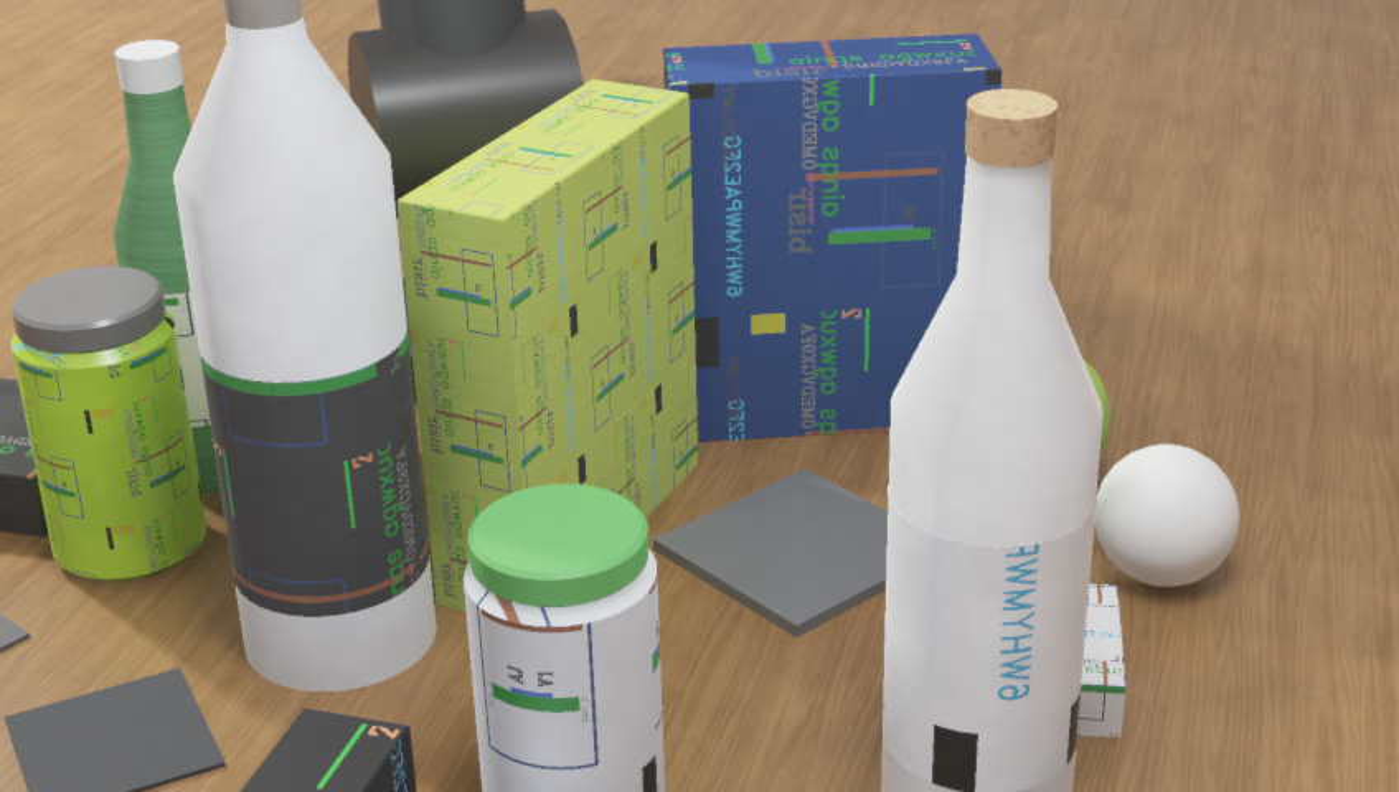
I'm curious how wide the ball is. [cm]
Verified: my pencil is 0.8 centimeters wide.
6.5 centimeters

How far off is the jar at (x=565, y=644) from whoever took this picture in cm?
73.8 centimeters

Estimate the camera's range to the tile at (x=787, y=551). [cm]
98.8 centimeters

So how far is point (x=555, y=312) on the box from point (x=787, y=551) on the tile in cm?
17.7 centimeters

